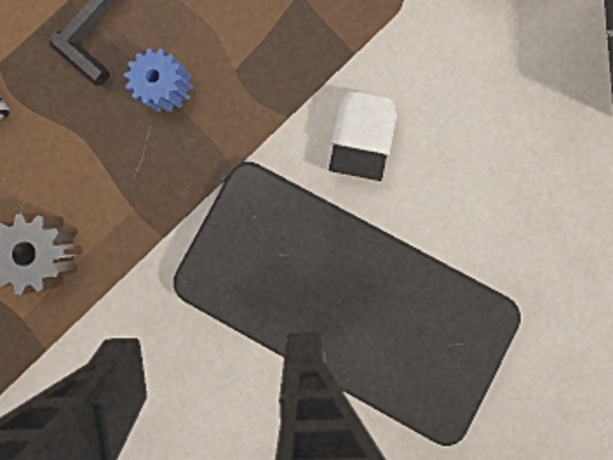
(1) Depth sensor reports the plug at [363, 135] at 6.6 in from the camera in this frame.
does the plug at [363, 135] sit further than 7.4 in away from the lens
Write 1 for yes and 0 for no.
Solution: 0
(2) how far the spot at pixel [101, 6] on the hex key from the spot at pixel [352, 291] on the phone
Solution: I get 5.1 in.
